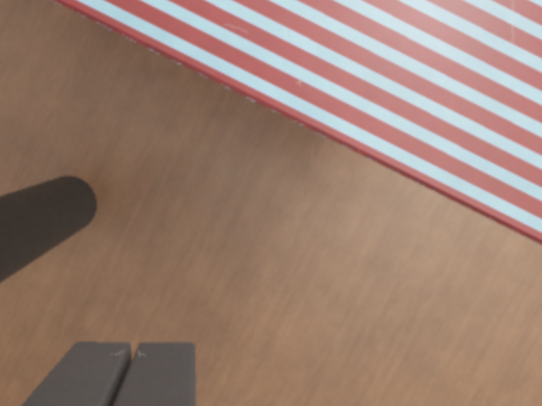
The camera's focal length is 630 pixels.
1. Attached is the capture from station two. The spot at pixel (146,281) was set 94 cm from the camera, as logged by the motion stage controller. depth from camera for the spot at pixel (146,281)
94 cm
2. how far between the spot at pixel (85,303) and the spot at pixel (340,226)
approx. 39.9 cm
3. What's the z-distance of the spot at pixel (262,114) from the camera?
approx. 90.9 cm
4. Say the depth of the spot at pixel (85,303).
approx. 94.3 cm
